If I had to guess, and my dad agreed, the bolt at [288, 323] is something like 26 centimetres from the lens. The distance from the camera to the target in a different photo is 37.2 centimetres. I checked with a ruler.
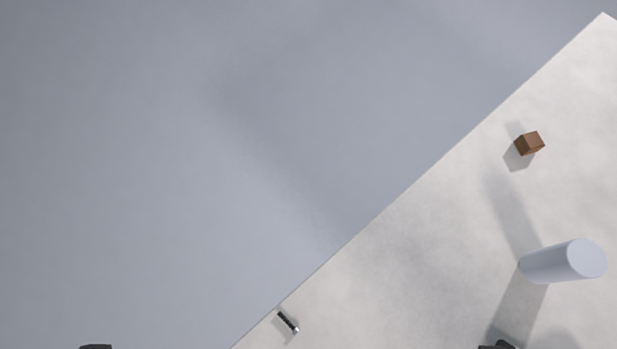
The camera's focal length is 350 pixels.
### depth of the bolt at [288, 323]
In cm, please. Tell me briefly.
The camera is separated from the bolt at [288, 323] by 36.4 centimeters.

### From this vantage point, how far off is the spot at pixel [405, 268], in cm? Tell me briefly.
Along the camera's viewing axis, the spot at pixel [405, 268] is 38.5 centimeters out.

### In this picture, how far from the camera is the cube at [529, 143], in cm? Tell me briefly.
The depth of the cube at [529, 143] is 41 centimeters.

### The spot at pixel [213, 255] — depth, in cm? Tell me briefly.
Along the camera's viewing axis, the spot at pixel [213, 255] is 121.4 centimeters out.

